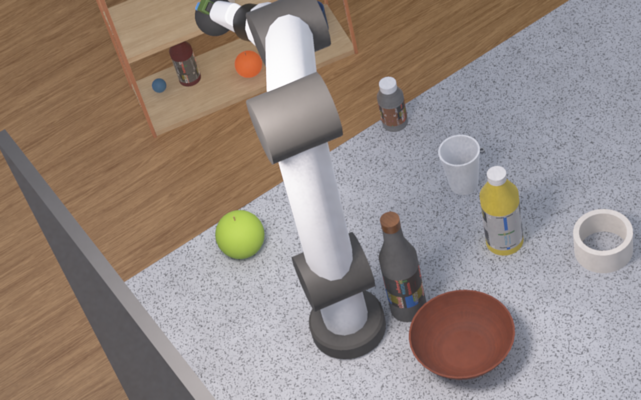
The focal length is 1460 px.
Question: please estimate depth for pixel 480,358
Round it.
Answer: 2.3m from the camera.

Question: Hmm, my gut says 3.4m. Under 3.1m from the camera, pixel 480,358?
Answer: yes

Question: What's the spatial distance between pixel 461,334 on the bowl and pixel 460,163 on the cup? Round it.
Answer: The distance is about 0.3m.

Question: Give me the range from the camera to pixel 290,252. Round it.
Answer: About 2.5m.

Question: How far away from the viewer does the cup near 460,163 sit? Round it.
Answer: Somewhere near 2.5m.

